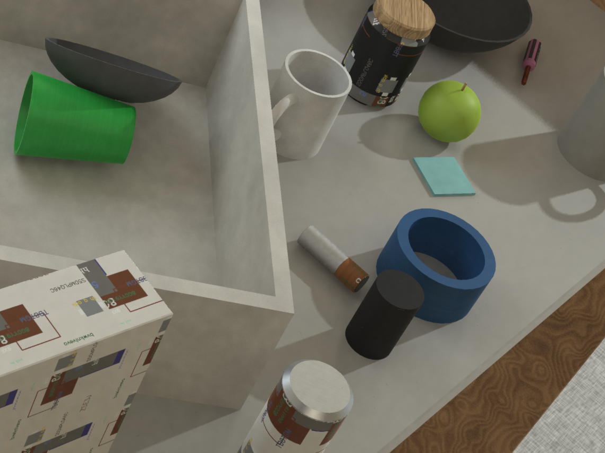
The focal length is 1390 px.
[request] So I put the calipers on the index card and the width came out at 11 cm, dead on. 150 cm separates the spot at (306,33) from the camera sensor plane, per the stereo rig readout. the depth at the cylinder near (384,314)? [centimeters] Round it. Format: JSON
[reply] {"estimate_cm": 116}
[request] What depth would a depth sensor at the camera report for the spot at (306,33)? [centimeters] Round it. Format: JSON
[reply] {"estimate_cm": 150}
